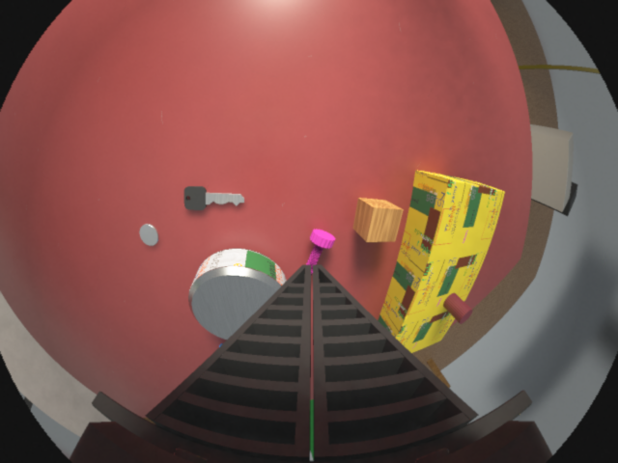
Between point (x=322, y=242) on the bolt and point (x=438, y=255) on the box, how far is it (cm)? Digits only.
10.4

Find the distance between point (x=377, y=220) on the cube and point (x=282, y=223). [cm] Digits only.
7.3

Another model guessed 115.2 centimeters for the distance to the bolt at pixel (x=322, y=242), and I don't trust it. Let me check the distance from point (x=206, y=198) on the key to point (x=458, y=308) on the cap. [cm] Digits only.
26.1

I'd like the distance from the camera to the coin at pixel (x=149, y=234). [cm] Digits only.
13.9

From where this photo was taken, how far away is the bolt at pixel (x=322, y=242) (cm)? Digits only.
15.5

